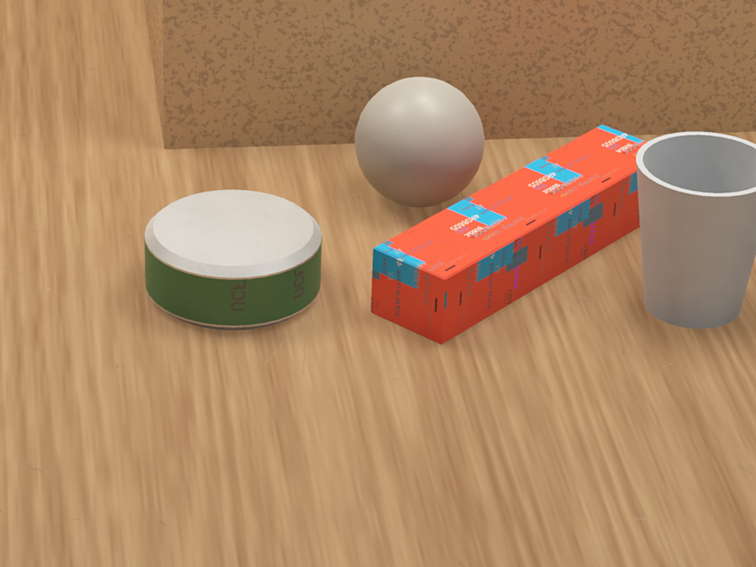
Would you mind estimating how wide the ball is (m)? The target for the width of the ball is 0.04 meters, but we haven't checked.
0.07 meters
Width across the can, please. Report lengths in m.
0.08 meters
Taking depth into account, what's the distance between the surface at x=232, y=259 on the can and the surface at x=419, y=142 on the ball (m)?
0.14 meters
